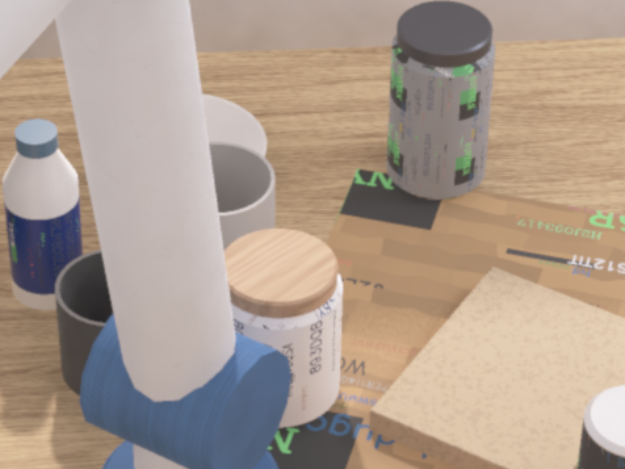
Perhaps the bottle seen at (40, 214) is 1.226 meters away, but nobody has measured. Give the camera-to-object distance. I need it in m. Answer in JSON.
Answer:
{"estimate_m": 1.569}
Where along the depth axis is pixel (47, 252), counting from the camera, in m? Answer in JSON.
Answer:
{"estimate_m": 1.593}
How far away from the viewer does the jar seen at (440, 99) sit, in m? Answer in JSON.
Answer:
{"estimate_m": 1.665}
